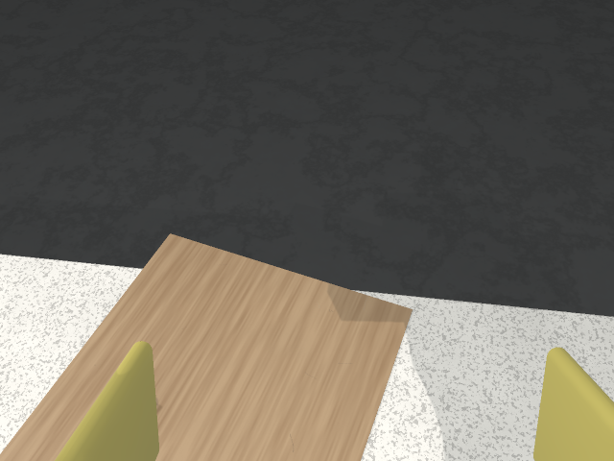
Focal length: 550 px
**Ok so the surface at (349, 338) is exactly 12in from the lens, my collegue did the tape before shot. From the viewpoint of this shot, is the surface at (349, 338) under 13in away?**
Yes

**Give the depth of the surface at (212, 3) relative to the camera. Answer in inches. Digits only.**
76.5

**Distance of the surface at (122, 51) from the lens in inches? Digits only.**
68.7

